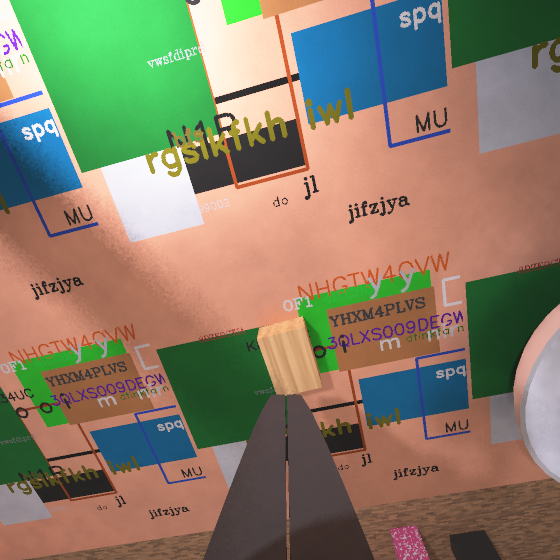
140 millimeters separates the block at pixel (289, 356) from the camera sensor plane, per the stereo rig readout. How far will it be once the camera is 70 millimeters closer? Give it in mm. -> 70 millimeters
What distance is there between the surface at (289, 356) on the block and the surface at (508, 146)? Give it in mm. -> 135 millimeters
